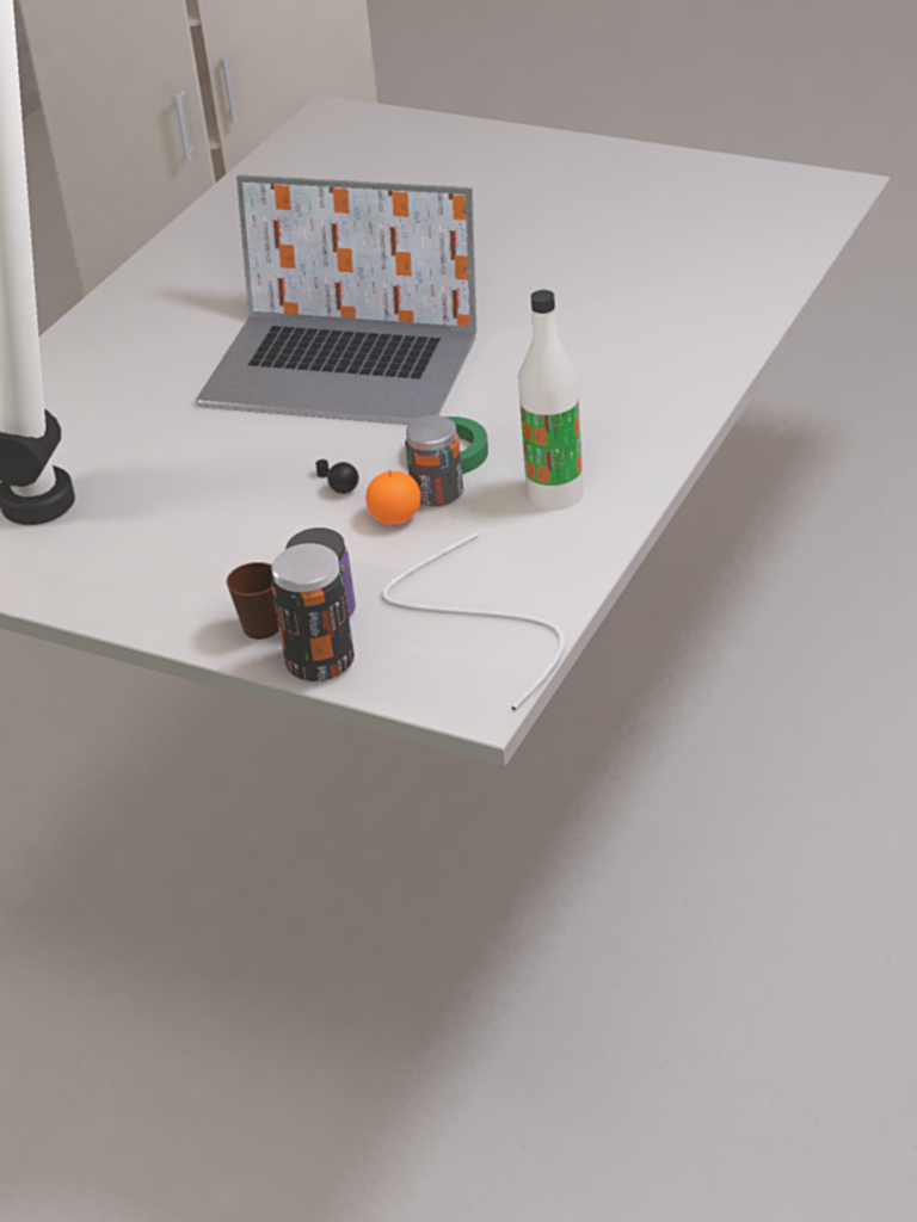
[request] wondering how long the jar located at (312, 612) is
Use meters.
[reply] 0.17
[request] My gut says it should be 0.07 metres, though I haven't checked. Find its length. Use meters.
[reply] 0.17
